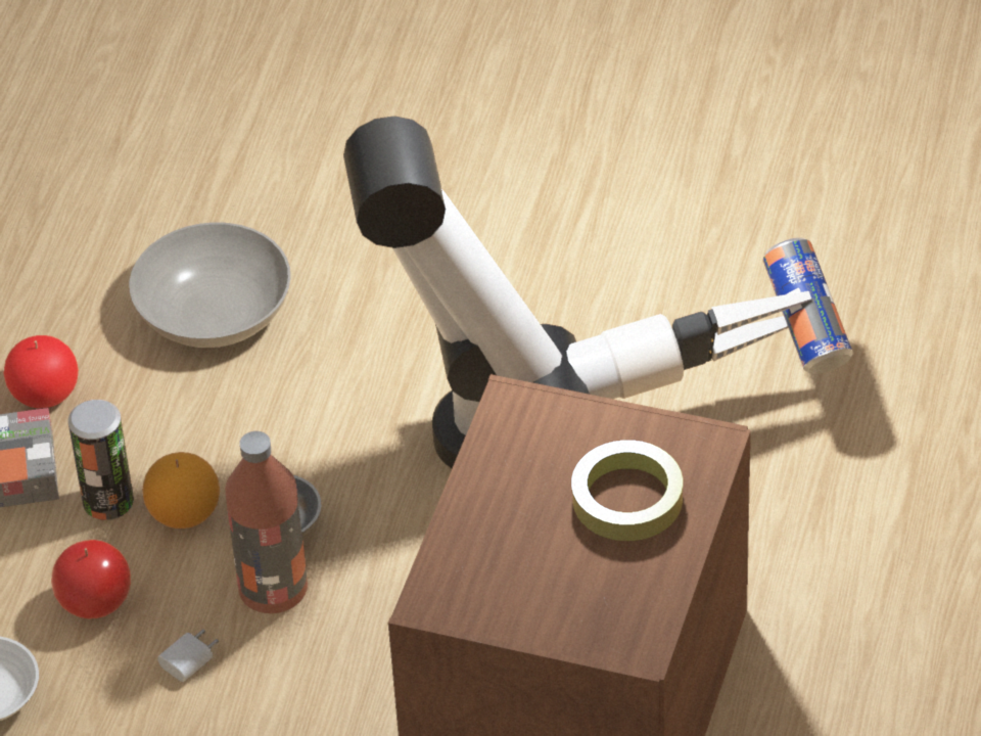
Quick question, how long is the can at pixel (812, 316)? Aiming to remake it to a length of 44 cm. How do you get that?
Distance from the camera ≈ 386.2 cm
Edge pixels: (783, 242), (831, 369)
Size in the image = √((831 - 783)² + (369 - 242)²) = 136 px
Focal length ≈ 3790 px
Physical size = distance from the camera × size in the image / focal length = 386.2 × 136 / 3790 = 13.9 cm
